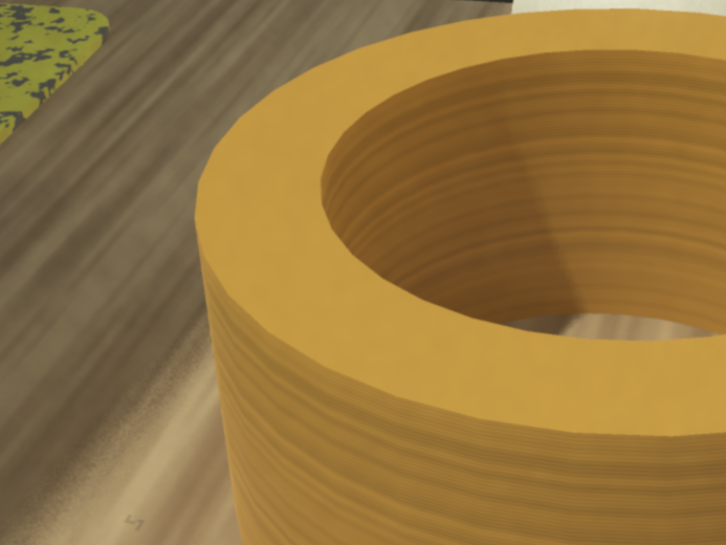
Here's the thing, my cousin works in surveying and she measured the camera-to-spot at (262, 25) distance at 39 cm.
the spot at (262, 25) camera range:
39 cm
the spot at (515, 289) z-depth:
26 cm
